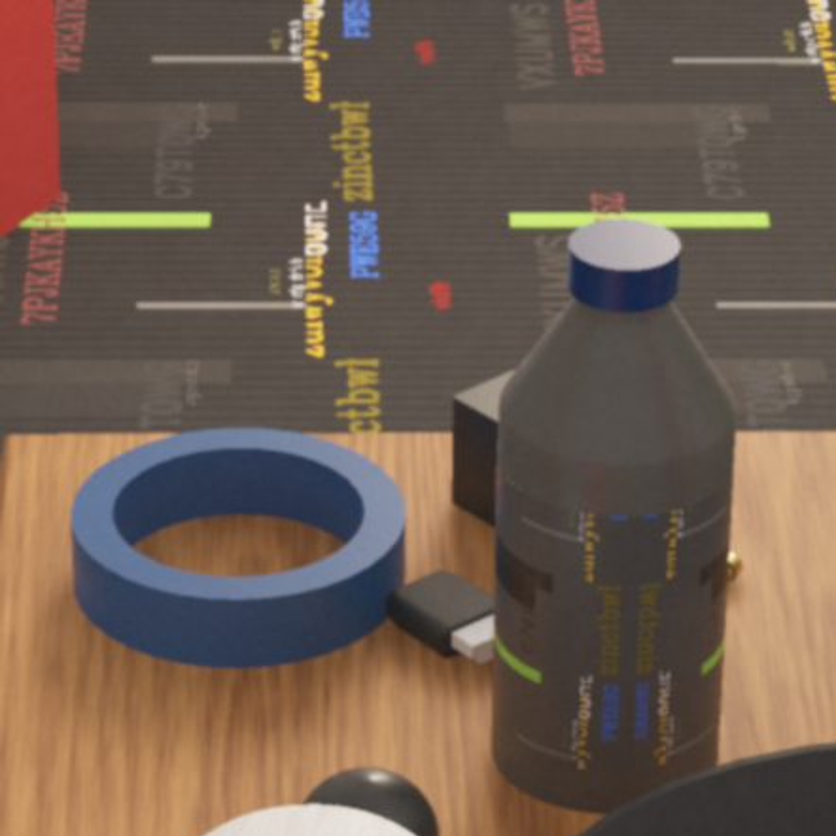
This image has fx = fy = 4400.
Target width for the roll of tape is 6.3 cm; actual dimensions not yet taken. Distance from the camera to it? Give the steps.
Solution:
Real size ≈ 9.8 cm
Opposite edges: (72, 548), (403, 548)
Size in pixels = 403 − 72 = 331 px
Distance from the camera = focal length × real size ÷ size in pixels = 4400 × 9.8 ÷ 331 = 130.3 cm
